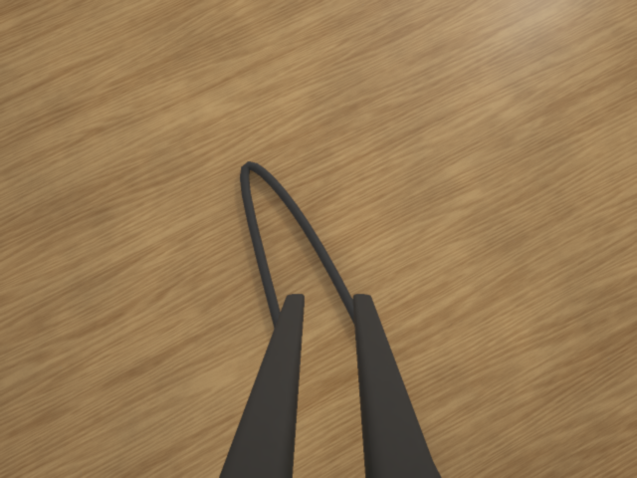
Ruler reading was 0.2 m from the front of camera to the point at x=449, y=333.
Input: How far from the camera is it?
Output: 0.2 m
